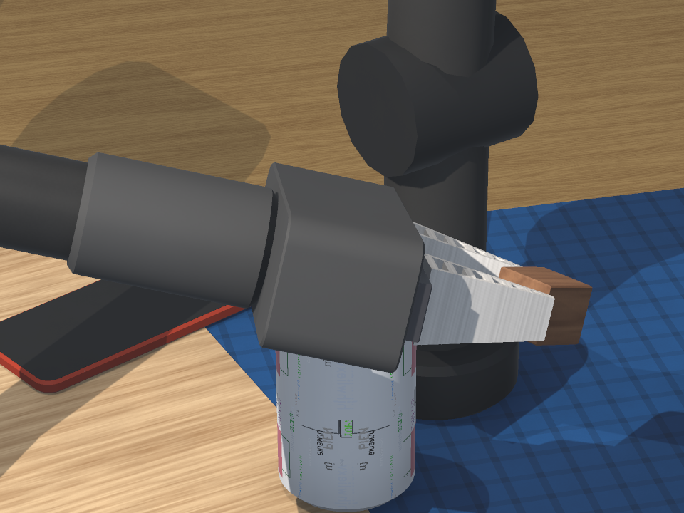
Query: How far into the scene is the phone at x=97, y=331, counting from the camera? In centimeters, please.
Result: 144.7 centimeters.
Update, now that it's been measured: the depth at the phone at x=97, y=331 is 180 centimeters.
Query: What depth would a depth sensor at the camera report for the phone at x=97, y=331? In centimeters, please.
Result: 180 centimeters.
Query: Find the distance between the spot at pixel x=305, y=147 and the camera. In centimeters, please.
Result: 418 centimeters.
